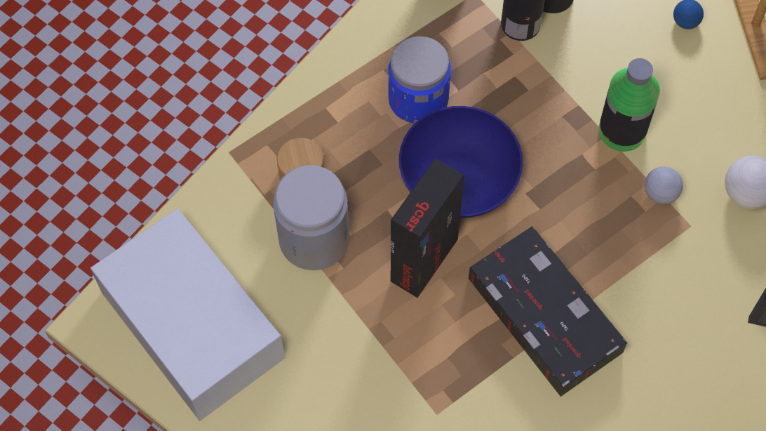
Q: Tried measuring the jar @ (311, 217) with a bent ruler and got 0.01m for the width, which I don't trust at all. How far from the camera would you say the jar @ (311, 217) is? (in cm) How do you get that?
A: True size ≈ 8.4 cm
Edge pixels: (276, 222), (347, 212)
Size in pixels = √((347 - 276)² + (222 - 212)²) = 72 px
Focal length ≈ 1480 px
Depth = focal length × true size / size in pixels = 1480 × 8.4 / 72 = 172.7 cm
